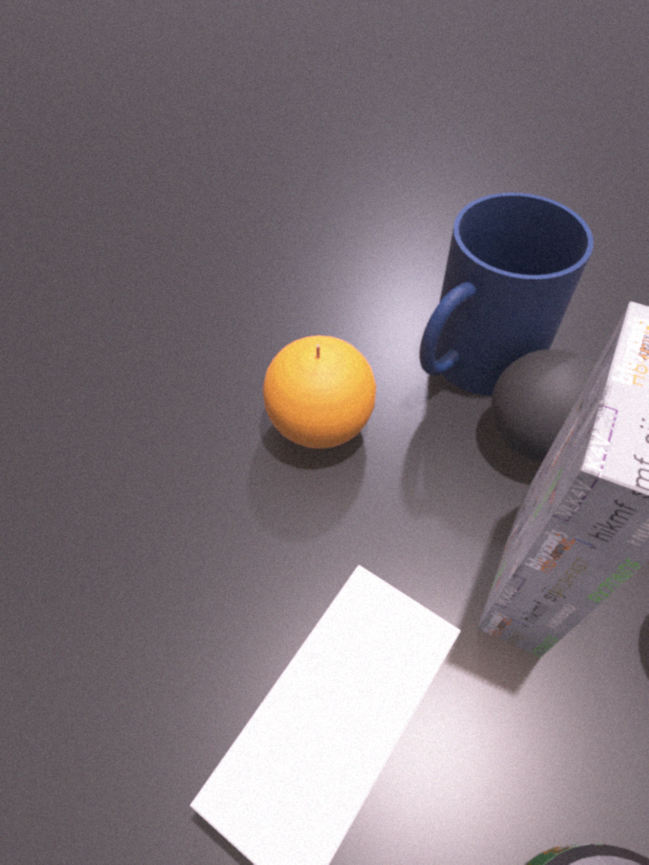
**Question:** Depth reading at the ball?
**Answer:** 34.4 cm

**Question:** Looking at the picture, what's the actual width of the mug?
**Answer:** 8.1 cm

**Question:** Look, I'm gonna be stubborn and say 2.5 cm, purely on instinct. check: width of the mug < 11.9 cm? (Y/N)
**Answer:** Y

